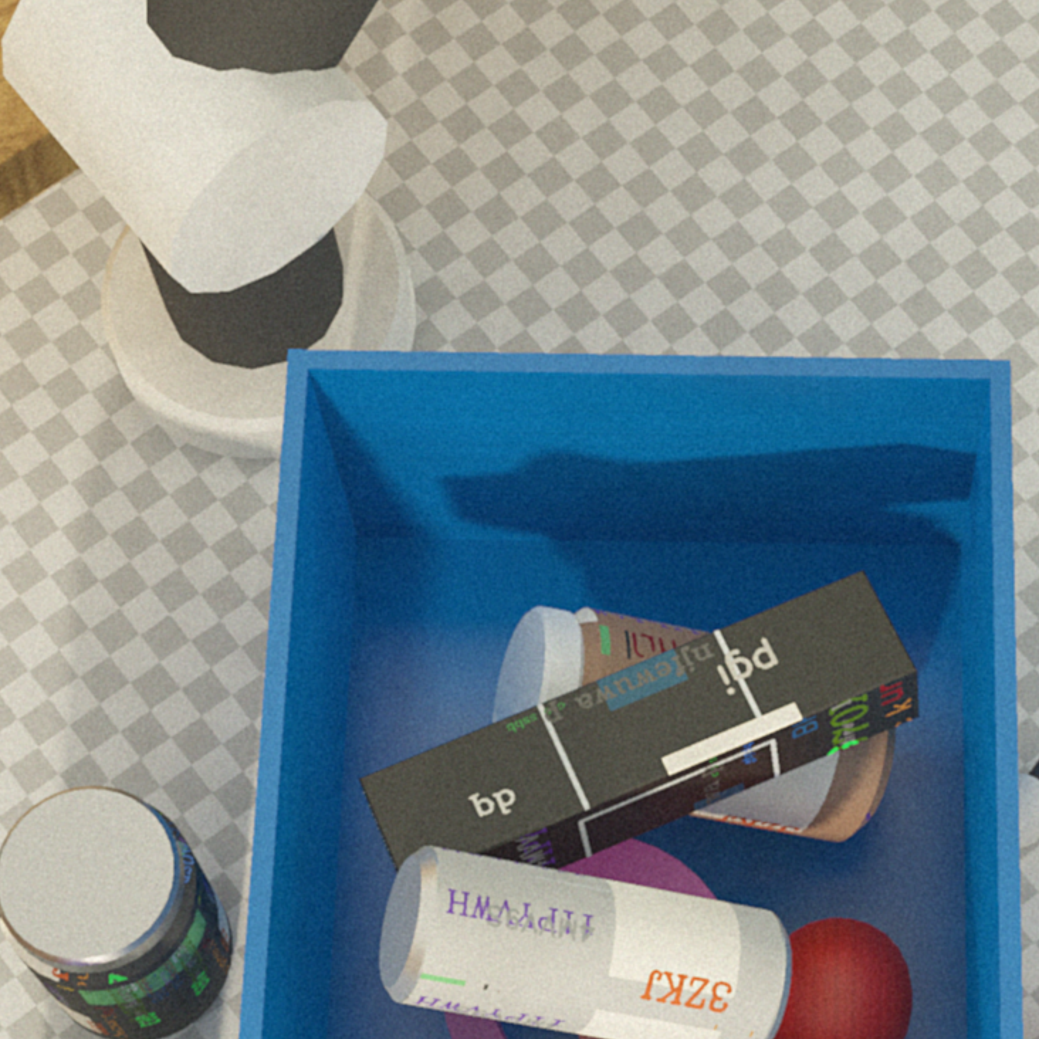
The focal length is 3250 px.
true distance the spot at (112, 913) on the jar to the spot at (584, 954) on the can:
0.177 meters
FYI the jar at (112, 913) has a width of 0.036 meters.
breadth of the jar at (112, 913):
0.036 meters
